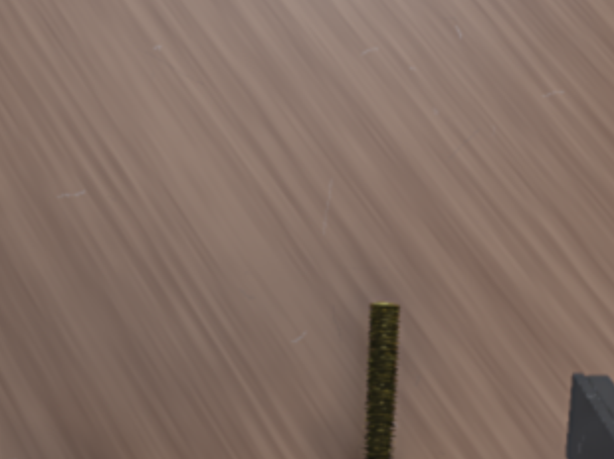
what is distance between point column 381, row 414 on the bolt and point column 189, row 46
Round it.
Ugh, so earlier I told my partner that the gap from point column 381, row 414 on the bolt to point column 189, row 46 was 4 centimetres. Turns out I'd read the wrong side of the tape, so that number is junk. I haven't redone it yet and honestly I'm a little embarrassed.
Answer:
about 11 centimetres
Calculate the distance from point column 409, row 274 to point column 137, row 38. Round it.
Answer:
about 10 centimetres
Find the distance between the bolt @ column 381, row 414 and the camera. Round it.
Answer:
about 22 centimetres
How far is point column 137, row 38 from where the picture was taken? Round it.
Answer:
about 25 centimetres
